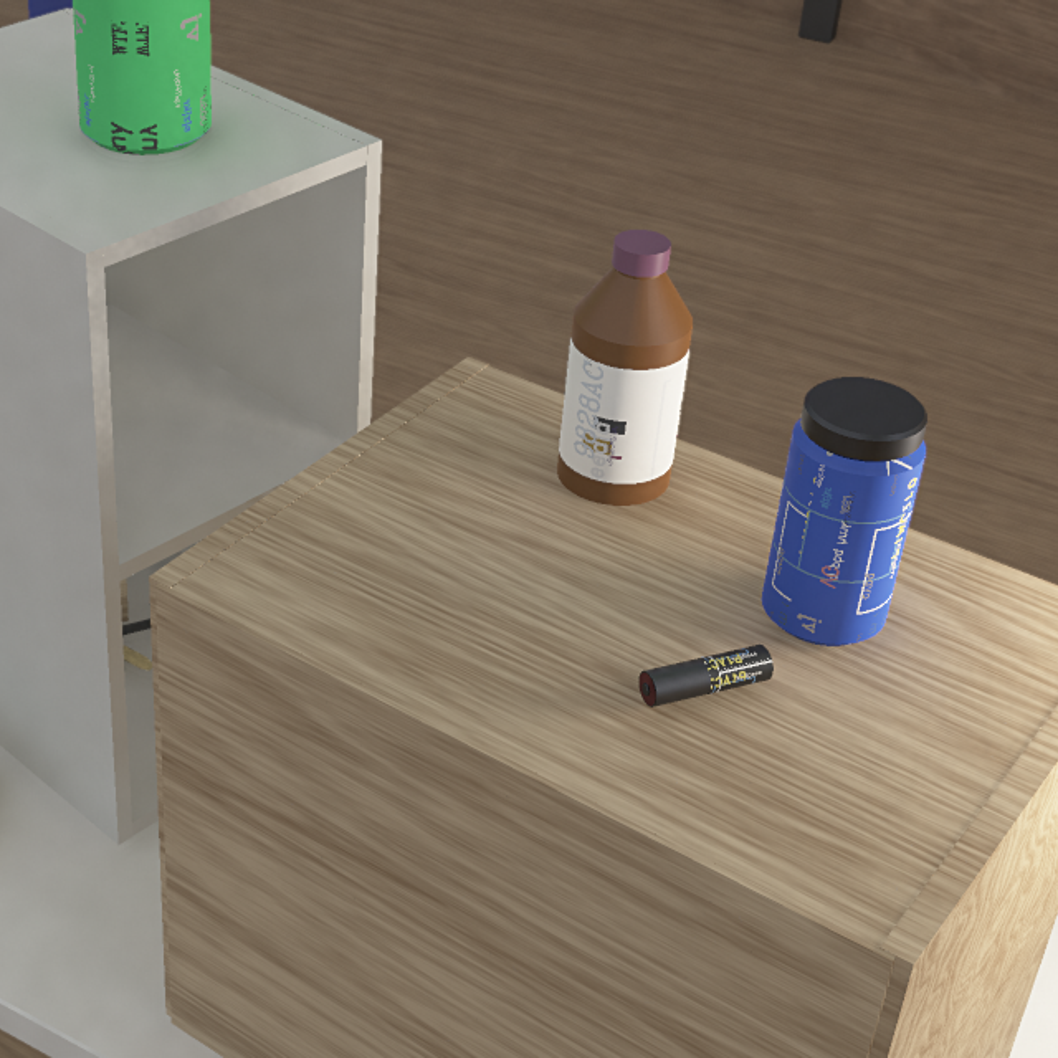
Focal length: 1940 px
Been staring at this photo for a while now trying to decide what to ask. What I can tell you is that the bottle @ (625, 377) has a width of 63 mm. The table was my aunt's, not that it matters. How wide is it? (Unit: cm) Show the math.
Actual size = 6.3 cm (from the question)
No estimate is needed, so the answer is 6.3 cm.
